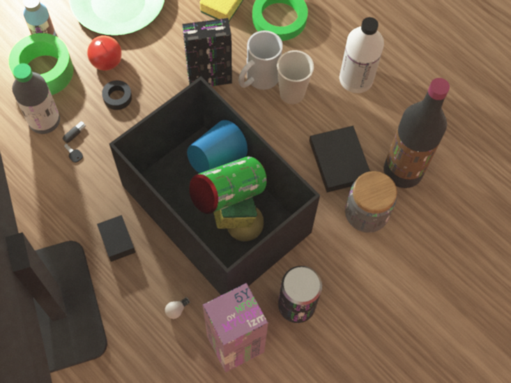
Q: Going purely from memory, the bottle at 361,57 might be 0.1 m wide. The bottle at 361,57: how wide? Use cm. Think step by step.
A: Depth ≈ 149.2 cm
Opposite edges: (345, 51), (379, 58)
Size in pixels = √((379 − 345)² + (58 − 51)²) = 35 px
Focal length ≈ 810 px
Actual size = depth × size in pixels / focal length = 149.2 × 35 / 810 = 6.4 cm
